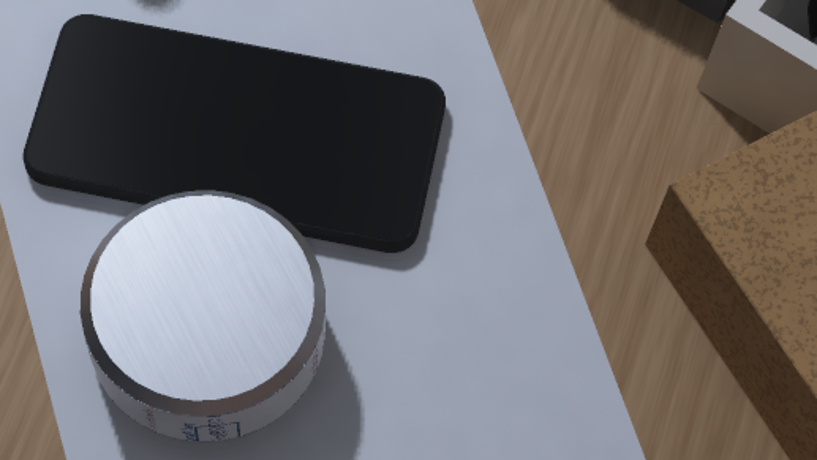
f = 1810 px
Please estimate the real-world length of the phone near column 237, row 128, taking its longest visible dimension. 150 millimeters.
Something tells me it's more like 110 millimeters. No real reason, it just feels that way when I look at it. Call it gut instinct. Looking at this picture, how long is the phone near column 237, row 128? 150 millimeters.
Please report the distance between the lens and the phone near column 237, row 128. 676 millimeters.
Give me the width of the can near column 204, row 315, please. 83 millimeters.
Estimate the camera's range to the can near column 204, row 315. 620 millimeters.
